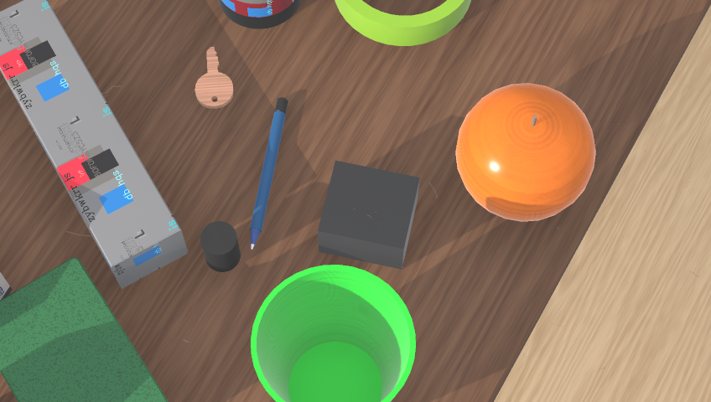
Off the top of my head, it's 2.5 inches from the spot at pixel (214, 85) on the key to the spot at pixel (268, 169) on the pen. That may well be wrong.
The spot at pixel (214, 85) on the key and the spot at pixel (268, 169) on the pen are 2.8 inches apart.
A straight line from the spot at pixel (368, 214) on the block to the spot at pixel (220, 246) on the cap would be 3.5 inches long.
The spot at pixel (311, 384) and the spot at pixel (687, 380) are 41.3 inches apart.
